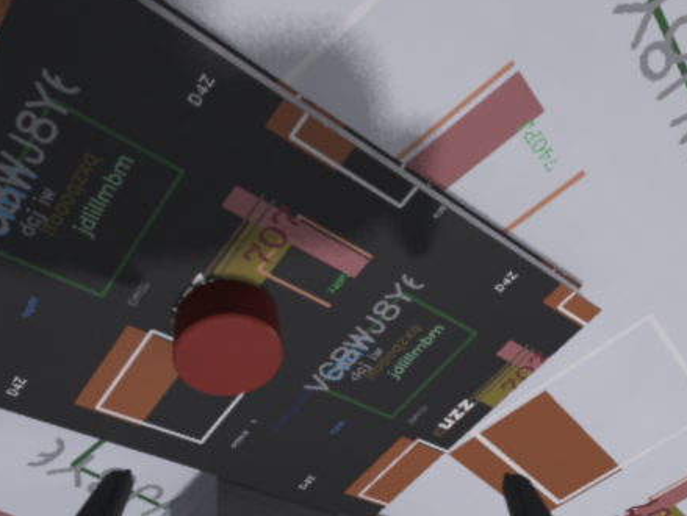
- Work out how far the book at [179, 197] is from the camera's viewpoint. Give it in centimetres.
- around 19.1 centimetres
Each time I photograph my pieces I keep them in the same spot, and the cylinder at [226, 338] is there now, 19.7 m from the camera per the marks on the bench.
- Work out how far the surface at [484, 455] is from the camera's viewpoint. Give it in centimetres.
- around 31.5 centimetres
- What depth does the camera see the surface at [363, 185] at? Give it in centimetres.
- around 19.9 centimetres
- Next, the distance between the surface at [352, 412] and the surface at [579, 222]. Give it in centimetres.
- around 11.6 centimetres
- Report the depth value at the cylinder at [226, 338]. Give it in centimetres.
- It looks closer to 19.7 centimetres, so I'd double-check that 19.7 m.
